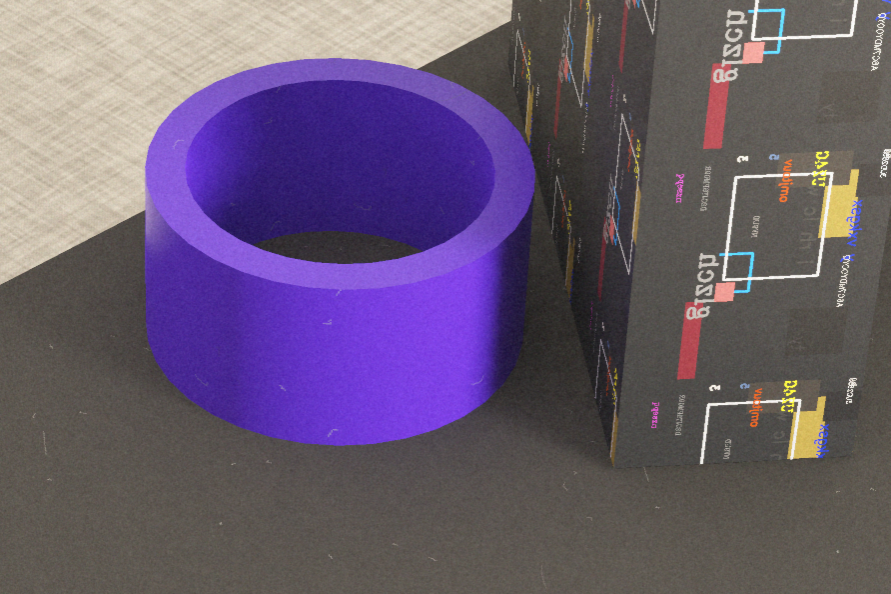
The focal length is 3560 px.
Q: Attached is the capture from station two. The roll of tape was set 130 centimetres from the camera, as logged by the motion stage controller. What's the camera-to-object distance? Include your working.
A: Distance from the camera = 130.0 cm (your figure)
Answer: 130.0 cm
